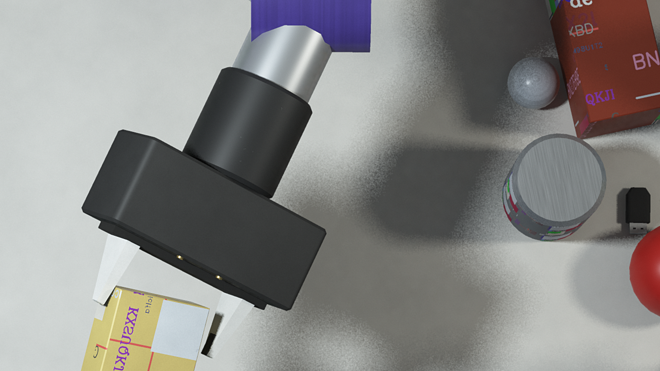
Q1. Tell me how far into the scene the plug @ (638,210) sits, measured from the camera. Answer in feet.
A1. 6.8 feet.

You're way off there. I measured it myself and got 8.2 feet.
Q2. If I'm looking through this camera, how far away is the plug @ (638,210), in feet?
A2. 8.2 feet.

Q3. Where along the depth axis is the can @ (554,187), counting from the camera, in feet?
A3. 7.8 feet.

